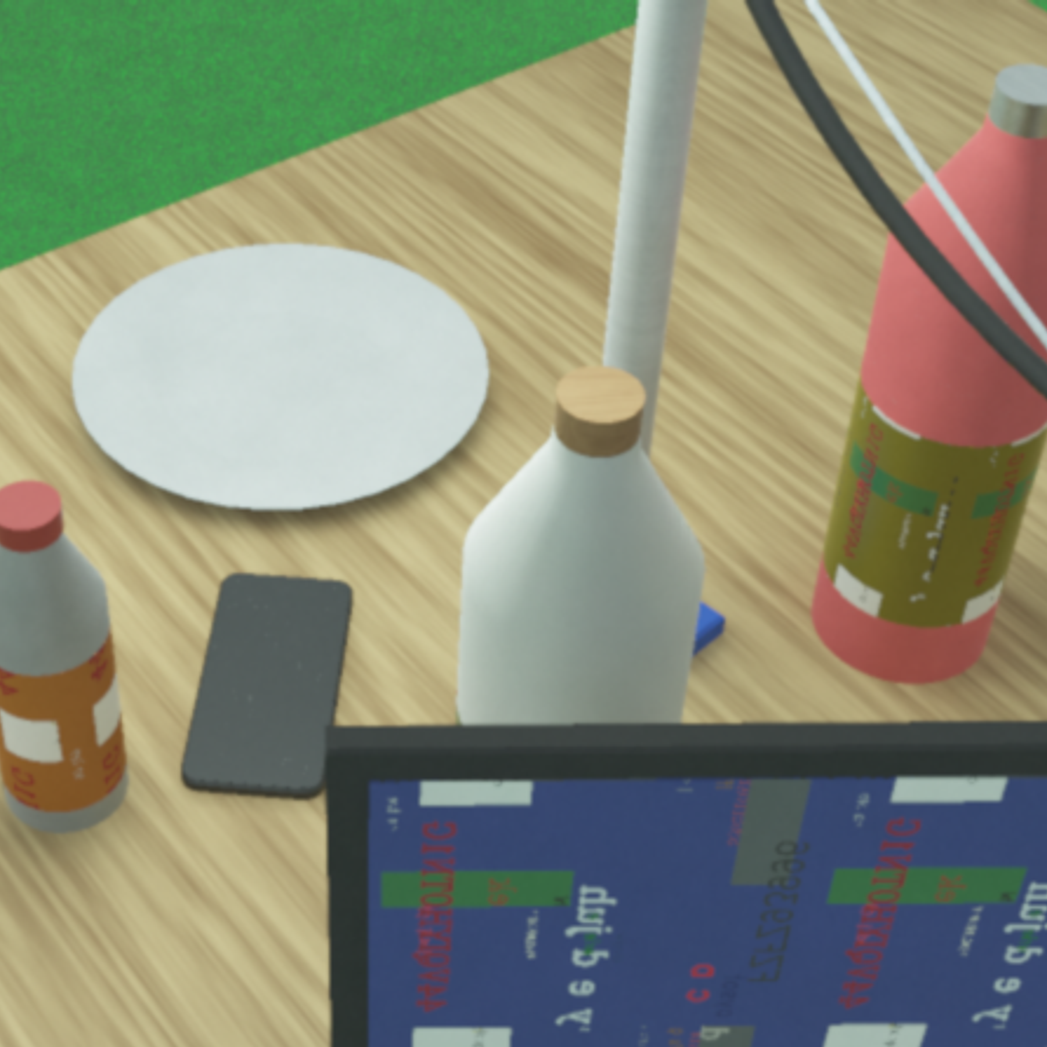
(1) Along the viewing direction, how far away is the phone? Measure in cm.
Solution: Approximately 104 centimetres
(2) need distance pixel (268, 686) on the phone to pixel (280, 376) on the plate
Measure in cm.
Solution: Approximately 24.1 centimetres
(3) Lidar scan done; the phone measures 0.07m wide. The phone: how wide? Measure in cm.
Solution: 7 centimetres
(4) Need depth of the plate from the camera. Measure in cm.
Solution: Approximately 124.9 centimetres
